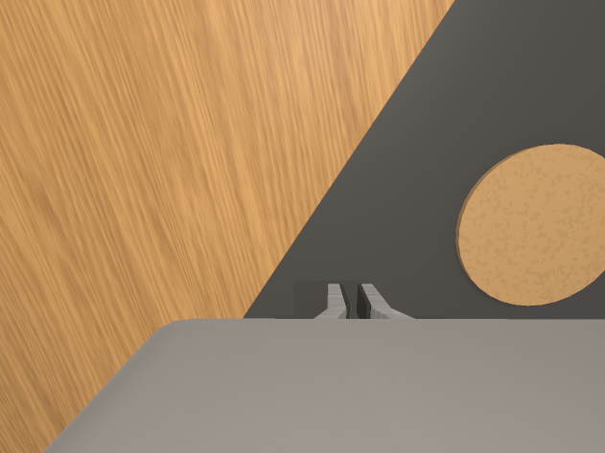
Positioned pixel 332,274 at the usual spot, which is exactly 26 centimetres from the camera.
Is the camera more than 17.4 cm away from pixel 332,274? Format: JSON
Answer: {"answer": true}
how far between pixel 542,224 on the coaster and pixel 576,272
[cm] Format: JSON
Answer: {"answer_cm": 5.9}
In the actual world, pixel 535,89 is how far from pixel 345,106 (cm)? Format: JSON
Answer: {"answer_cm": 15.3}
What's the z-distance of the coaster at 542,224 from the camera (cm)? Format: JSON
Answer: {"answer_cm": 23.9}
